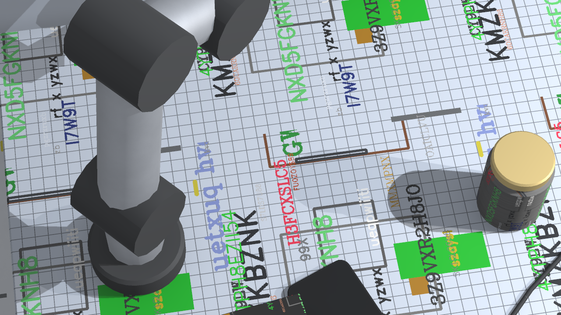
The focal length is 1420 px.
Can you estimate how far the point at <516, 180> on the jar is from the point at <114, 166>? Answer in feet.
1.4
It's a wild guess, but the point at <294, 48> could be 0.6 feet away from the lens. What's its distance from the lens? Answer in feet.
5.6
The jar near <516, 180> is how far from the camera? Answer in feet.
4.9
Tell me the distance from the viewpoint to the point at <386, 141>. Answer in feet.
5.4
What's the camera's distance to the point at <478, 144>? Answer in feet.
5.4
